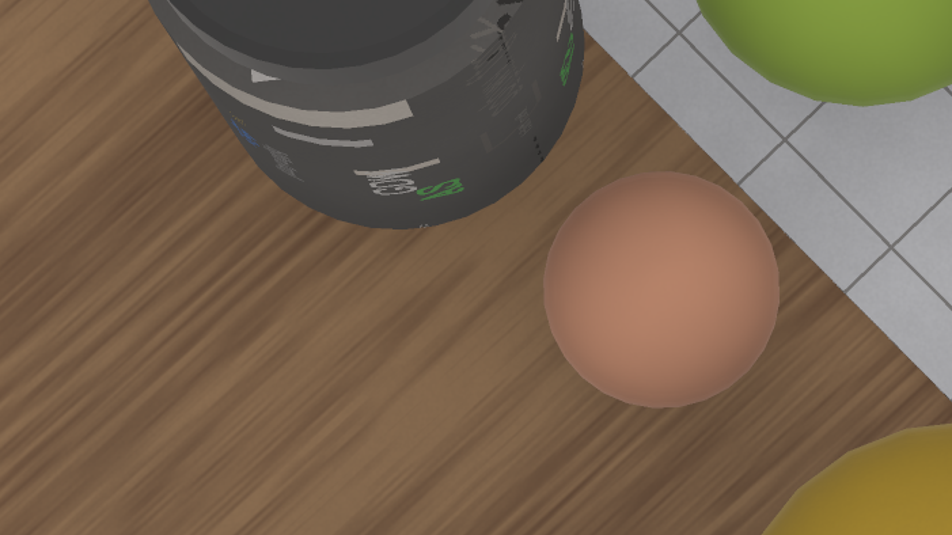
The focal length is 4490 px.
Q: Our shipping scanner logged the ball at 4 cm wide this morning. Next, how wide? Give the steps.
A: Actual size ≈ 4.0 cm (as stated)
Answer: 4.0 cm
